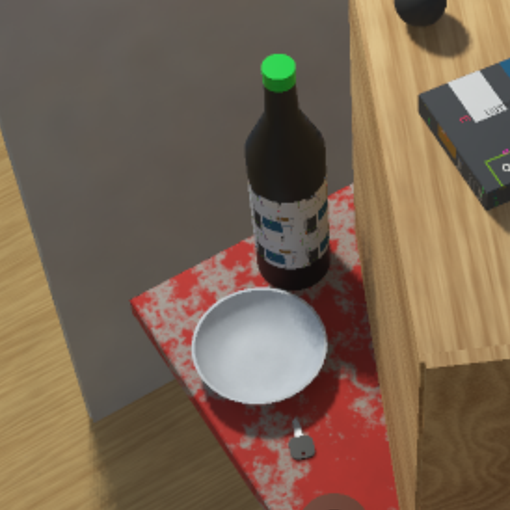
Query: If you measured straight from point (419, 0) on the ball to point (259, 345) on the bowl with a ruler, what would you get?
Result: approx. 1.5 feet
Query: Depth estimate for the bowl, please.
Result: approx. 5.2 feet
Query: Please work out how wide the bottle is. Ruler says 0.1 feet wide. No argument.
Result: 0.1 feet
